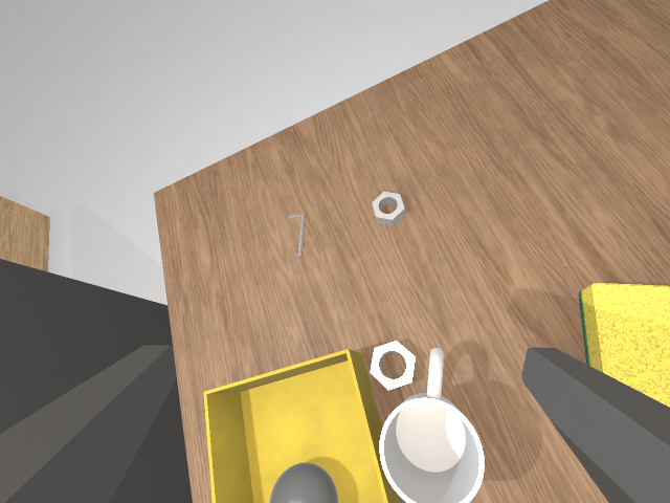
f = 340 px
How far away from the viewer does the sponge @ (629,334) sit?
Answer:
The depth is 261mm.
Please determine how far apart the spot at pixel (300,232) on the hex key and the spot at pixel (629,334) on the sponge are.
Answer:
I get 316mm.
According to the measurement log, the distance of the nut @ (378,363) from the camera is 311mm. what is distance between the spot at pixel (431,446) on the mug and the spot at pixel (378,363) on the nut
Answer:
It comes to 82mm.
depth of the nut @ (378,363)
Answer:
Using the given value, 311mm.
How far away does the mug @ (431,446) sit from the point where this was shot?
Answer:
292mm from the camera.
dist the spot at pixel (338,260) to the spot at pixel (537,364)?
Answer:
286mm
